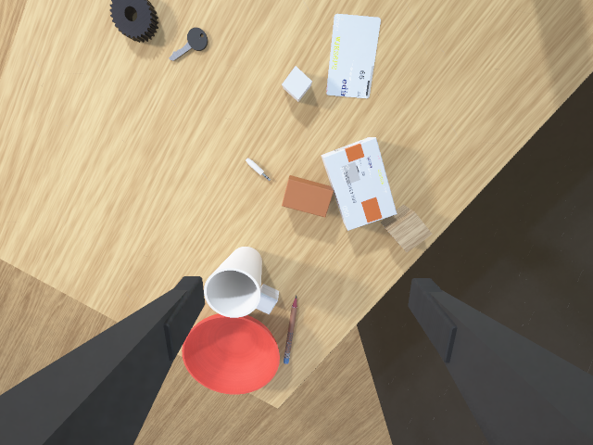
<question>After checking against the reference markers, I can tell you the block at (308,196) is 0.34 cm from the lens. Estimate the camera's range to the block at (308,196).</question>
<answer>It looks closer to 0.34 m, so I'd double-check that 0.34 cm.</answer>
